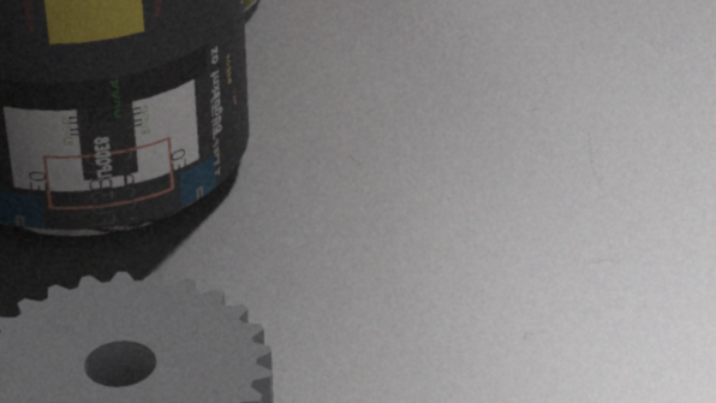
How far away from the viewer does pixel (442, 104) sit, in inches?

19.5

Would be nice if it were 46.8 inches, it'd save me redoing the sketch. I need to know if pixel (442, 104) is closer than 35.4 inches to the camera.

yes

